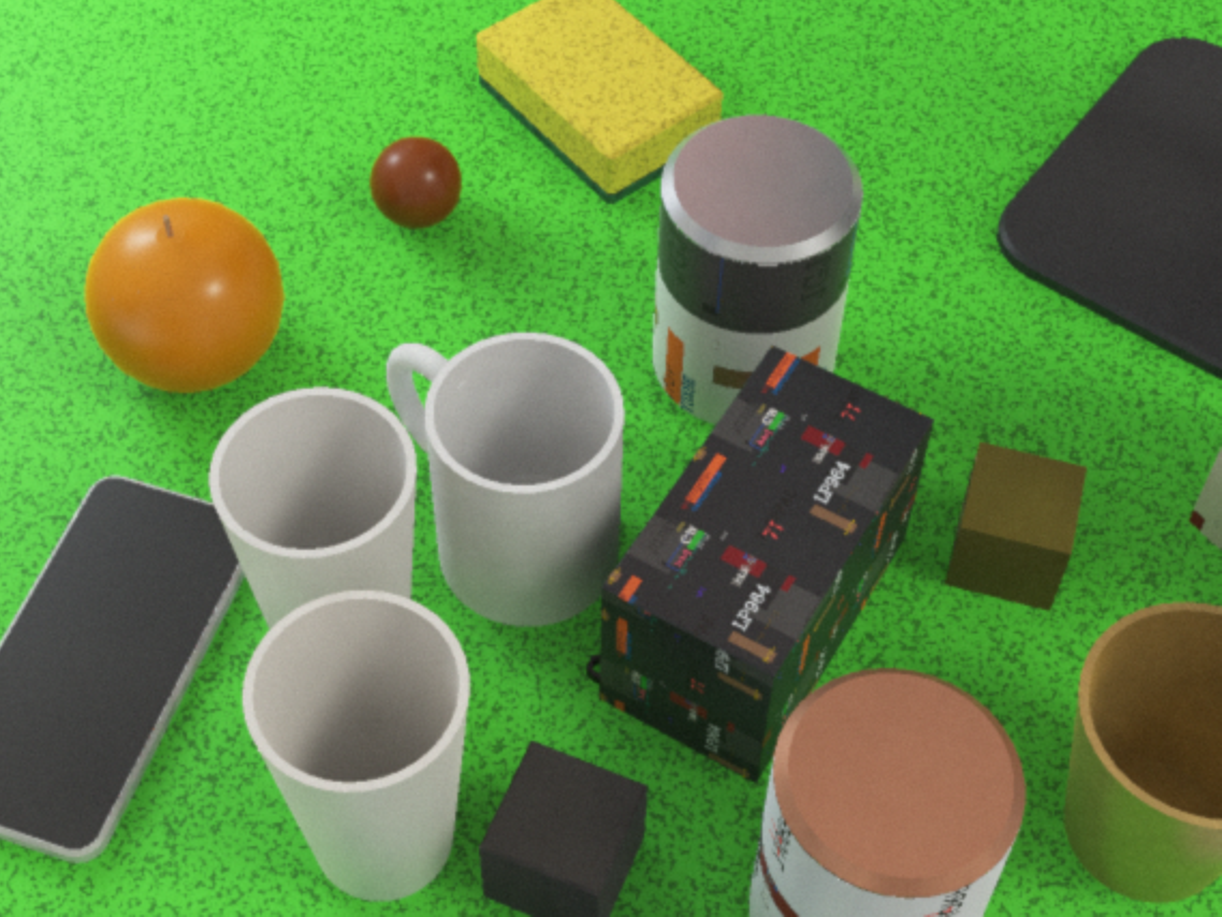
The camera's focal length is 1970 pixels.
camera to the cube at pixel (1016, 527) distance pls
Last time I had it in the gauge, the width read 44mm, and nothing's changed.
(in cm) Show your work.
Actual size = 4.4 cm (as stated)
Endpoints: (960, 512), (1073, 540)
Apparent size = √((1073 - 960)² + (540 - 512)²) = 116 px
Depth = focal length × actual size / apparent size = 1970 × 4.4 / 116 = 74.7 cm
